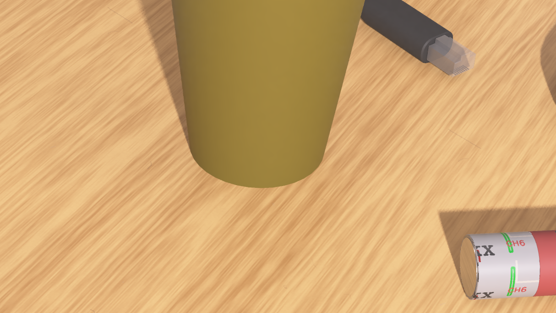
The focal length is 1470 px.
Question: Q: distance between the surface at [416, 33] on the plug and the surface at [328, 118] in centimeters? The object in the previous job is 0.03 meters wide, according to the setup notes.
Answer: 8.7 centimetres

